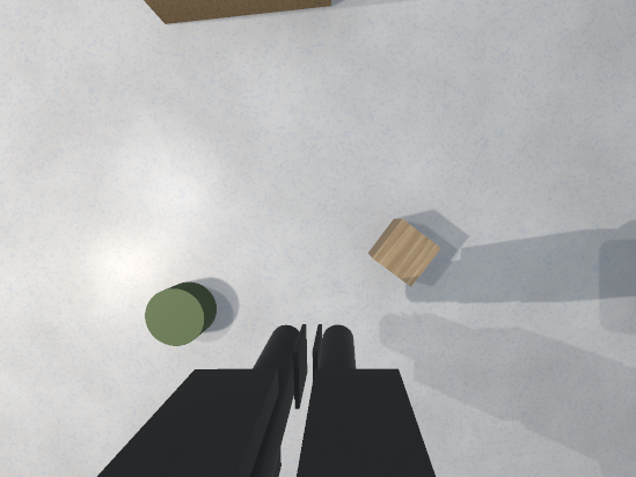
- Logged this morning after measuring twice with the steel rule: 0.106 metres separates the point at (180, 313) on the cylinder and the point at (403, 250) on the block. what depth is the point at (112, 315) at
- It's 0.171 metres away.
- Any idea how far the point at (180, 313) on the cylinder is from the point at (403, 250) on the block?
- 0.106 metres
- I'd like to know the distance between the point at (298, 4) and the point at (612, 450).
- It comes to 0.276 metres.
